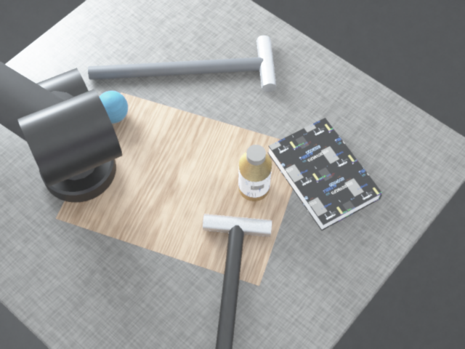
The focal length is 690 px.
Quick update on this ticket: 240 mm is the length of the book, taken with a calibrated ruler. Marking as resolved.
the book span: 240 mm.
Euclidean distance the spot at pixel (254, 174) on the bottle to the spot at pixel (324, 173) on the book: 194 mm.
